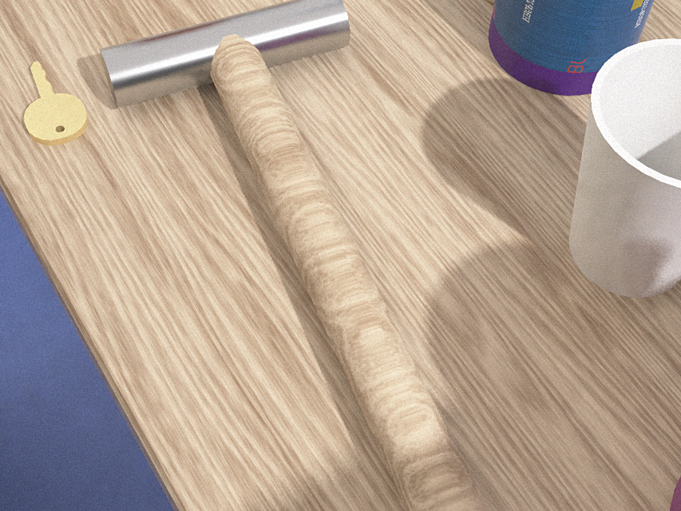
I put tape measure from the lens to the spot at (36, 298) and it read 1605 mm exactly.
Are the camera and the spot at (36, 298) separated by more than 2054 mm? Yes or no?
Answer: No.
